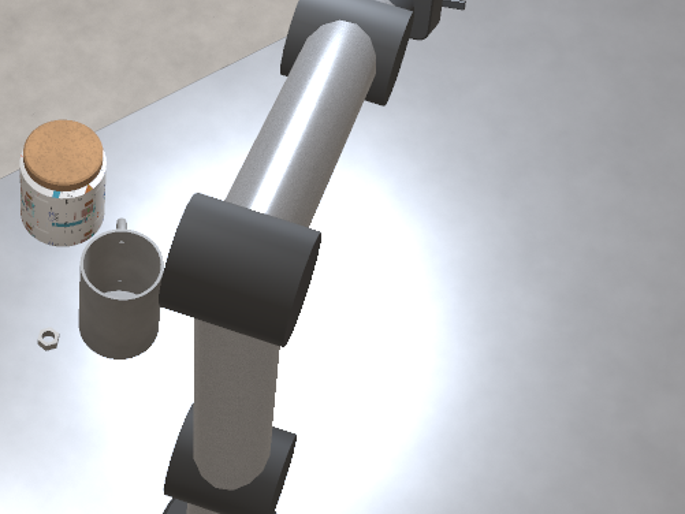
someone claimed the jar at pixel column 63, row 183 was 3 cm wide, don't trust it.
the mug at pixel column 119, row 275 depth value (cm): 233
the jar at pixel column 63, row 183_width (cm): 8
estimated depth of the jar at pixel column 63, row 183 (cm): 229
